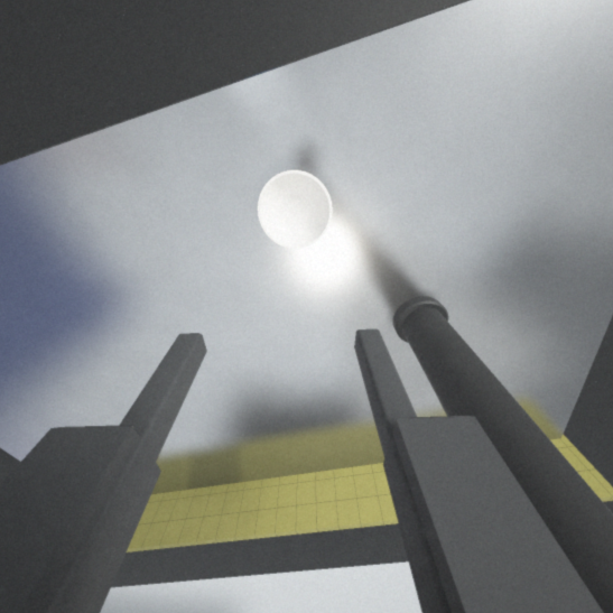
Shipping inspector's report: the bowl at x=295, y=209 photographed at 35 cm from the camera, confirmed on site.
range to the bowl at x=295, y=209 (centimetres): 35
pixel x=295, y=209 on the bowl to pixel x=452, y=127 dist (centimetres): 22
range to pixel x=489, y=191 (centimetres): 34
